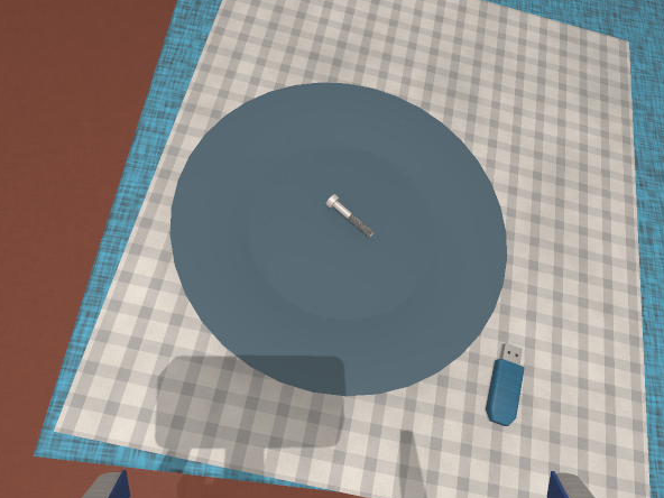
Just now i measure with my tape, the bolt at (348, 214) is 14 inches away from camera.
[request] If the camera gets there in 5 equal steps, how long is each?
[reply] 2.8 inches
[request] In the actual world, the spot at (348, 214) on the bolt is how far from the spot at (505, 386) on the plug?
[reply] Approx. 5.9 inches
